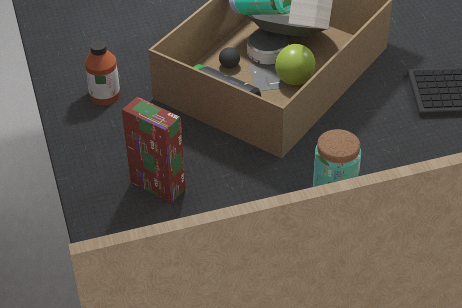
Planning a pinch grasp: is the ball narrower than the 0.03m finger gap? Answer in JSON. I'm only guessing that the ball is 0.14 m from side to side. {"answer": false}
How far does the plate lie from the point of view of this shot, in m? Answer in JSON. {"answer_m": 1.85}
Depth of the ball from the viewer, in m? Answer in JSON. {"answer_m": 1.88}
